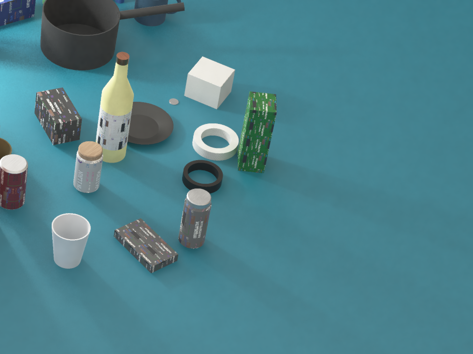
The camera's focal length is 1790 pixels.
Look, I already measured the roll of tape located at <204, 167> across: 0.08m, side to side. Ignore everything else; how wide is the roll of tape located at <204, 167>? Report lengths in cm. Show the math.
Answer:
True size ≈ 8.0 cm (your figure)
Answer: 8.0 cm
